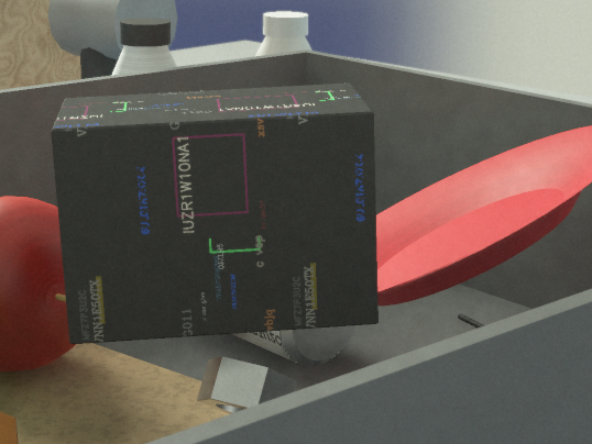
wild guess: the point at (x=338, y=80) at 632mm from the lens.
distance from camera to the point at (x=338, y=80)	821mm
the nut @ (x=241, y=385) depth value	513mm
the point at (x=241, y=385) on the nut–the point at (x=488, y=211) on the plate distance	167mm
